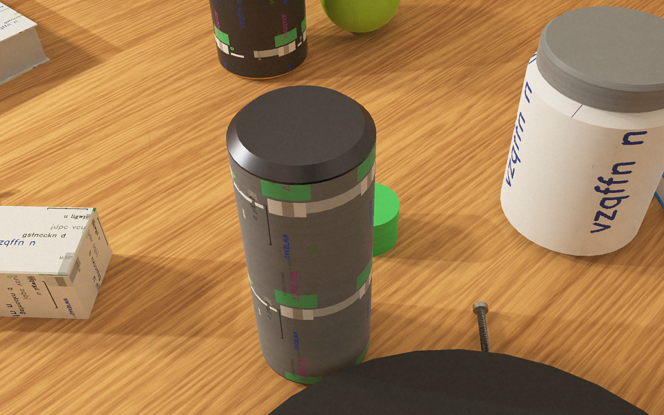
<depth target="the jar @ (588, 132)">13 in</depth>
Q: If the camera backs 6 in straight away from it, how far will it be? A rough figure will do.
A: That comes to 19 in.
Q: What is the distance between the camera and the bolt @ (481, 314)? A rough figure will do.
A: 14 in from the camera.
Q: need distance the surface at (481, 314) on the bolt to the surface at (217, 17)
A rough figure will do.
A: 11 in
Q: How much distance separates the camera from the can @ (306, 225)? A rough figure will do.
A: 10 in.
